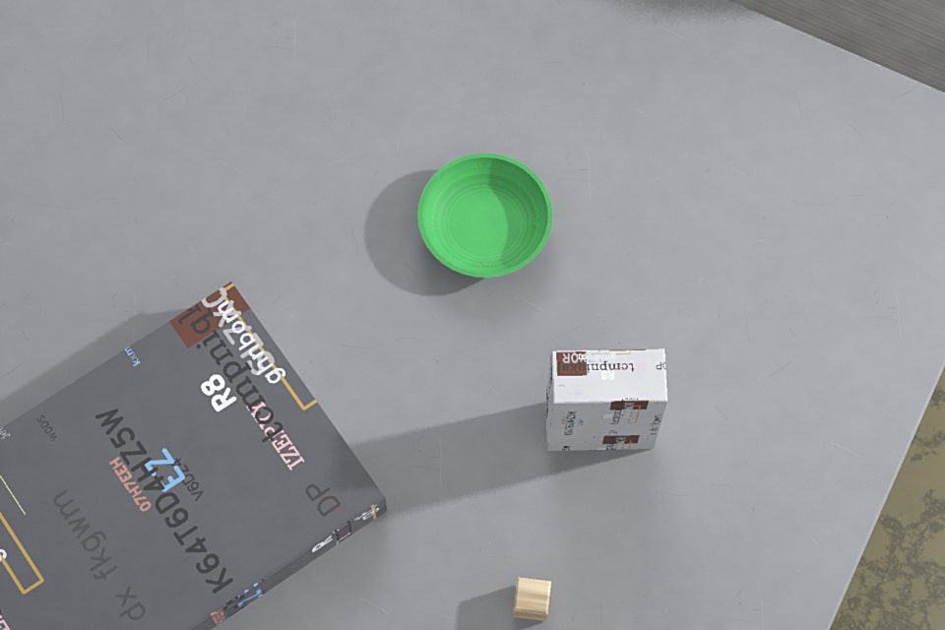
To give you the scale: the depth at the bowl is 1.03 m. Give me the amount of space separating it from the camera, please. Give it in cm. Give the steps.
Depth = 103.0 cm (your figure)
So the depth is 103.0 cm.
